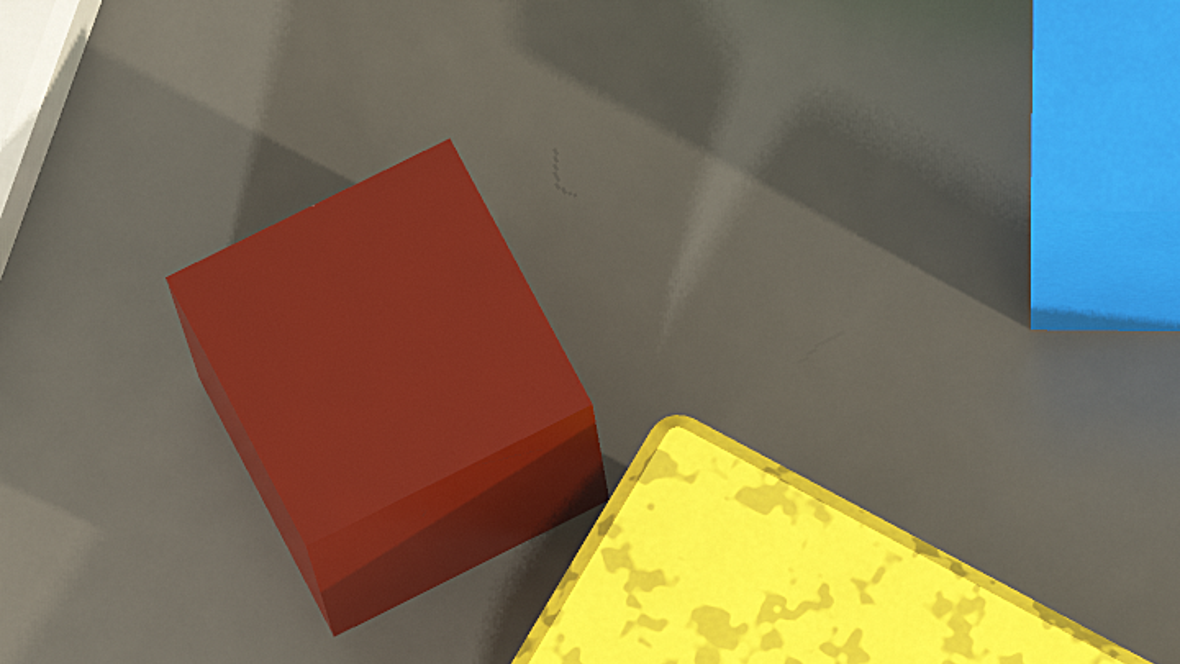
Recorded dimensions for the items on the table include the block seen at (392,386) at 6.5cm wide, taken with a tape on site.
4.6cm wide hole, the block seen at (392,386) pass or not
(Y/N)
N.
